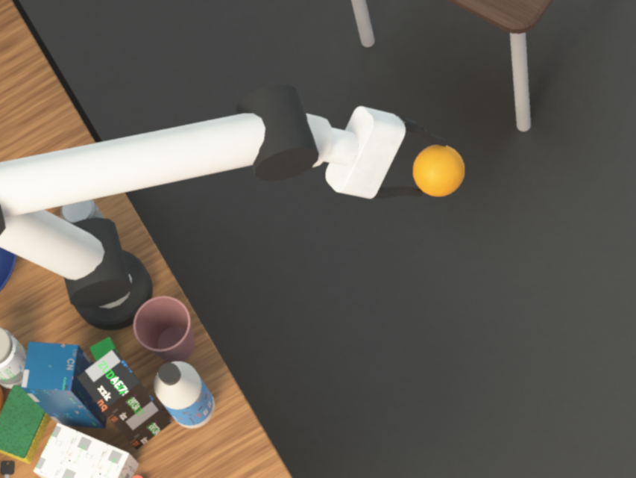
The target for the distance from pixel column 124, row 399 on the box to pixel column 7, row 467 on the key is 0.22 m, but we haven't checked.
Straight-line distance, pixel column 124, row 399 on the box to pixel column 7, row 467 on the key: 0.3 m.
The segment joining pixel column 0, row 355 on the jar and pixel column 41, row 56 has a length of 0.56 m.
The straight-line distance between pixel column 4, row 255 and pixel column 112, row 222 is 0.24 m.
